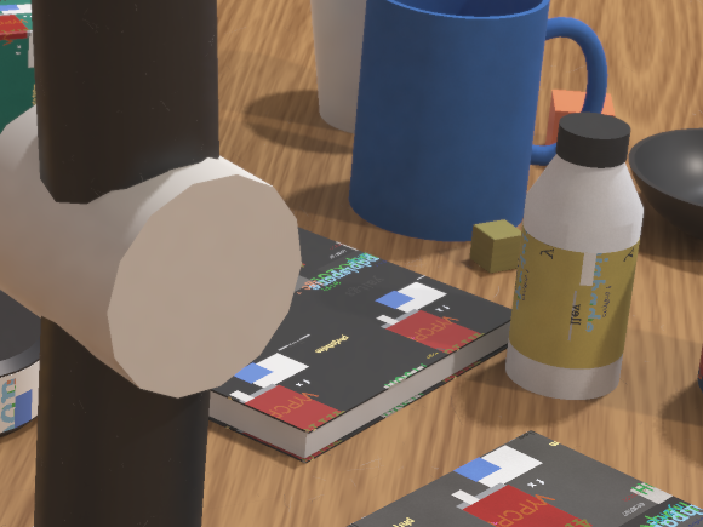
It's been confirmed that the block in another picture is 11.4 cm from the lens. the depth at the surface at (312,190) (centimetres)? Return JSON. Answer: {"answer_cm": 127.6}
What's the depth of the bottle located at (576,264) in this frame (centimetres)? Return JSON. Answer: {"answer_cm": 106.6}
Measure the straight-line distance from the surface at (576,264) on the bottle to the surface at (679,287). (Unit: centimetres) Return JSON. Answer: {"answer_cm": 15.4}
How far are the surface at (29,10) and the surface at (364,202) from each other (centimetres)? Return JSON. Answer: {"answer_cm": 19}
